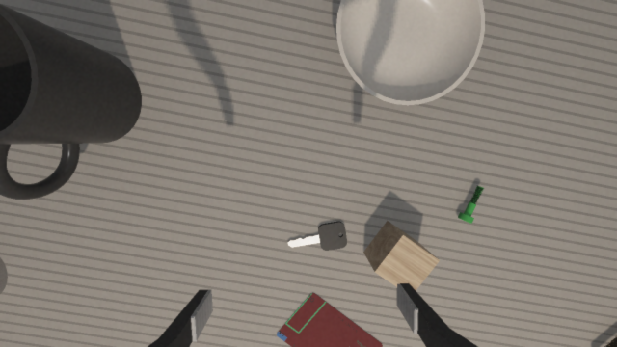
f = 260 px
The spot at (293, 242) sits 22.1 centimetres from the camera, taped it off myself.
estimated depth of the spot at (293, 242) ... 22.1 centimetres
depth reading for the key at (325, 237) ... 22.1 centimetres
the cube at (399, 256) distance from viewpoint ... 19.1 centimetres
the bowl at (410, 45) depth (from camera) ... 20.2 centimetres
